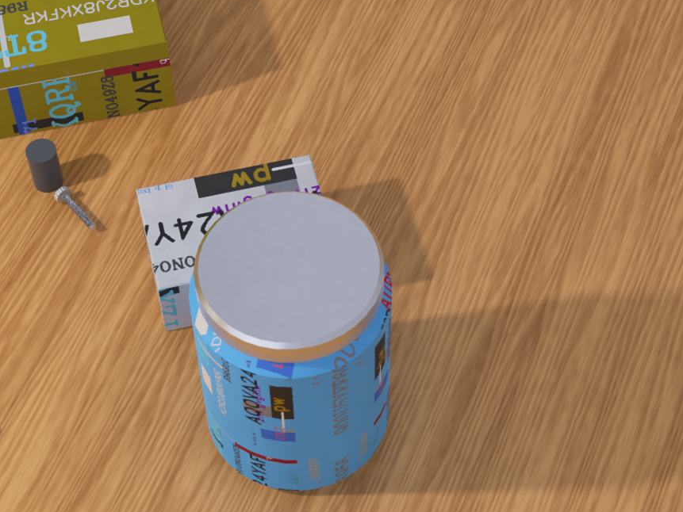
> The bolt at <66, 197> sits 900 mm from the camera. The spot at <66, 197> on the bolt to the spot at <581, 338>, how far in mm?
roughly 282 mm
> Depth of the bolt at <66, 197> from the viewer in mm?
900 mm
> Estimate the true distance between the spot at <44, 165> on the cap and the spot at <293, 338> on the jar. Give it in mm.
roughly 247 mm
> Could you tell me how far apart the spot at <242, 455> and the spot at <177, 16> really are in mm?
roughly 307 mm
